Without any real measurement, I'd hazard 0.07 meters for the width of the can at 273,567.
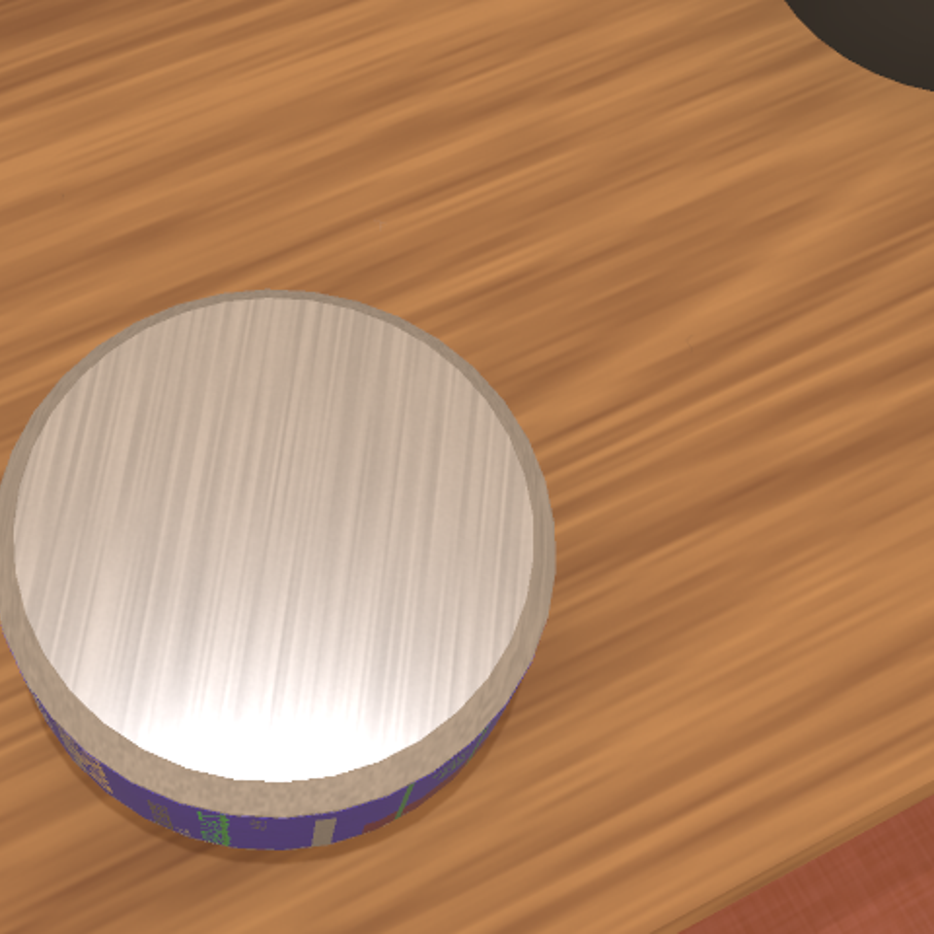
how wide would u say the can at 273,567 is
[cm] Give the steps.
Depth ≈ 21.8 cm
Opposite edges: (25, 426), (507, 701)
Size in pixels = sqrt((507 - 25)^2 + (701 - 426)^2) = 555 px
Focal length ≈ 1470 px
Real size = depth * size in pixels / focal length = 21.8 * 555 / 1470 = 8.2 cm
